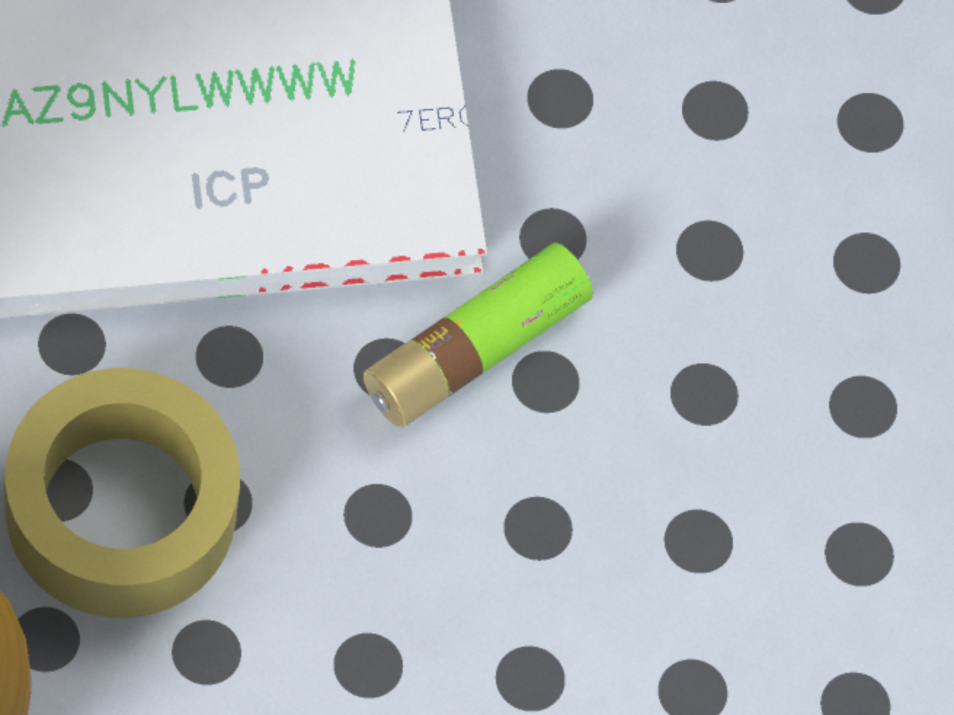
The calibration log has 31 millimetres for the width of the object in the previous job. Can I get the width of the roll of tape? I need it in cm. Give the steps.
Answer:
Depth ≈ 96.7 cm
Edge pixels: (6, 492), (239, 492)
Span in pixels = 239 − 6 = 233 px
Focal length ≈ 4770 px
Real span = depth × span in pixels ÷ focal length = 96.7 × 233 ÷ 4770 = 4.7 cm
